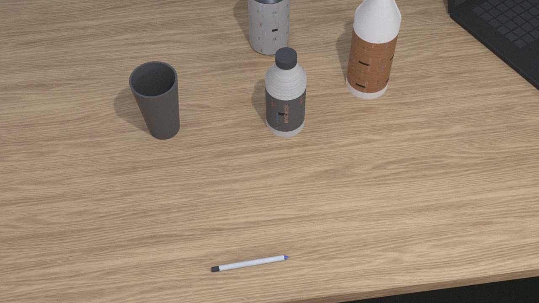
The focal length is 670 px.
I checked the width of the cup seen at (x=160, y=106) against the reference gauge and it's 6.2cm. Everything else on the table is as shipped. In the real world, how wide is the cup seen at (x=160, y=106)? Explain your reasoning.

True span = 6.2 cm, as given
No estimate is needed, so the answer is 6.2 cm.
